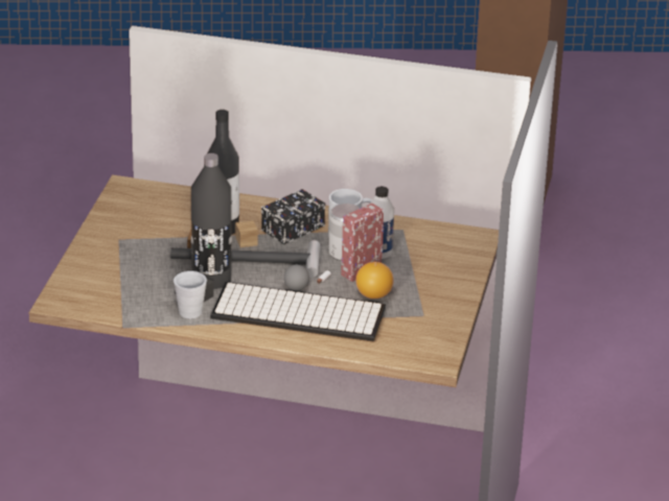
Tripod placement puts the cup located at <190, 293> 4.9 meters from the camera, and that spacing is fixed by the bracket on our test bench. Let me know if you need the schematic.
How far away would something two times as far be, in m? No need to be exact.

9.8

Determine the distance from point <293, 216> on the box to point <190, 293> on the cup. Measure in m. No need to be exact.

0.4

